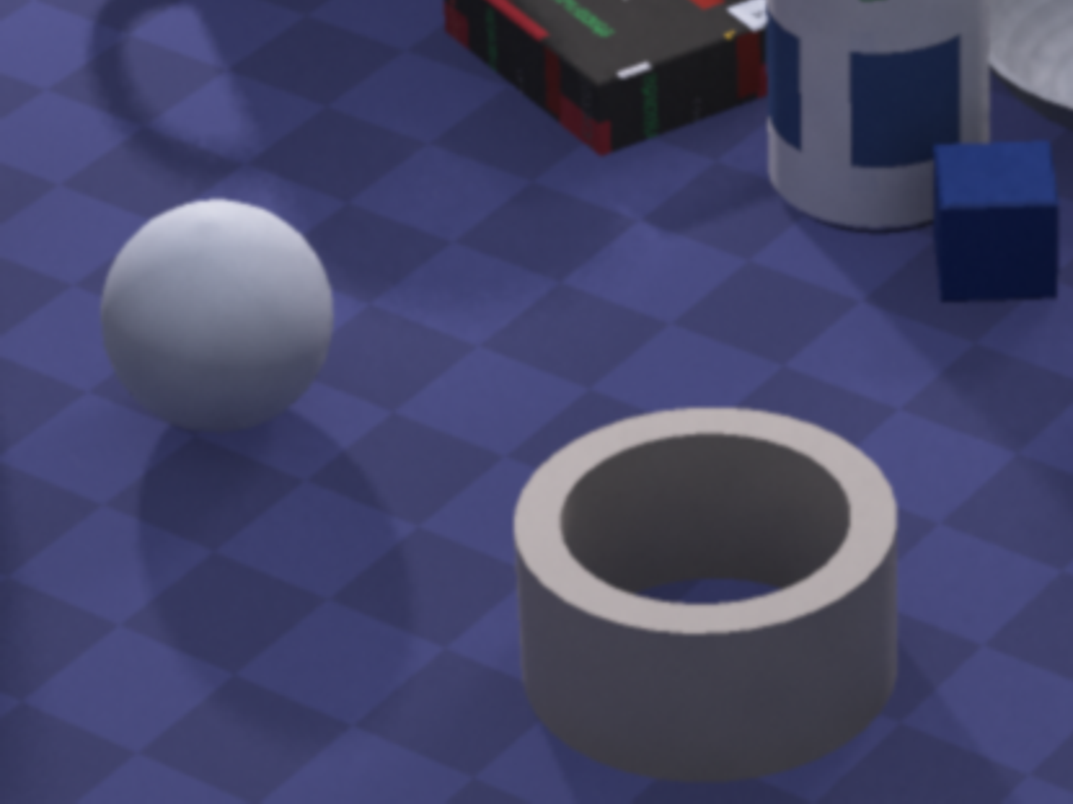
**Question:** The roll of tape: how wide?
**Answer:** 0.1 meters

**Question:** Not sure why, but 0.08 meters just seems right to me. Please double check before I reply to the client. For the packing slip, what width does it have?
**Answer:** 0.1 meters

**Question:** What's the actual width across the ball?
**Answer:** 0.06 meters

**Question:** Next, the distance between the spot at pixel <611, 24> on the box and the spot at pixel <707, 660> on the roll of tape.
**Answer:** 0.34 meters

